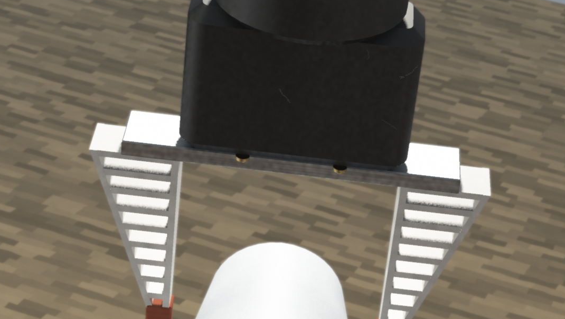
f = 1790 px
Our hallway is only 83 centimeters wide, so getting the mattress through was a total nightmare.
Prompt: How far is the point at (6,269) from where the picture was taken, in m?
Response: In camera coordinates, the point at (6,269) has a depth of 3.287 m.

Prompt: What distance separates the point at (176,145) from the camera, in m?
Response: The point at (176,145) has a depth from the camera of 0.623 m.

